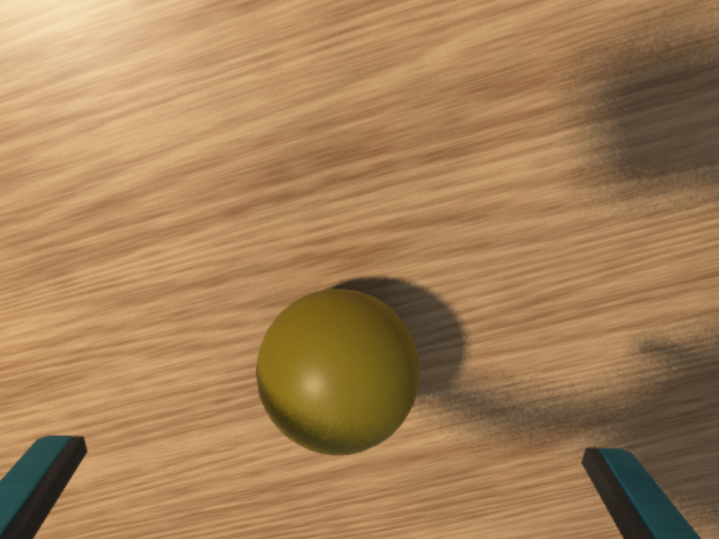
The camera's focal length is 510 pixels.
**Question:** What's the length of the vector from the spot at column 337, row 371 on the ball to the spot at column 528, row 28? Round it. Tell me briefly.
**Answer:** Around 9 cm, point to point.

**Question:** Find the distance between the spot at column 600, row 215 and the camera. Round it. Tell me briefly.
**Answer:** About 14 cm from the camera.

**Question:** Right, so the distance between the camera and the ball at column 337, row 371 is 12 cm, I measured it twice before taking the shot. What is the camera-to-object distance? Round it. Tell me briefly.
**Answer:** The camera is 12 cm from the ball at column 337, row 371.

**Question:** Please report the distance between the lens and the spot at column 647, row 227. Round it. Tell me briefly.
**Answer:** It's 15 cm away.

